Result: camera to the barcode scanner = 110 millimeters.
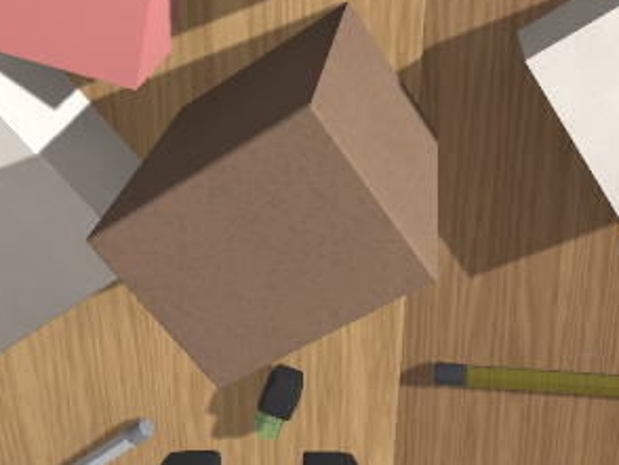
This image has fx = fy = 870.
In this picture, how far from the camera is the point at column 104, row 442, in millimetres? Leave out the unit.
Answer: 412
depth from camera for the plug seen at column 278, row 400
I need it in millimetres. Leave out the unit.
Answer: 367
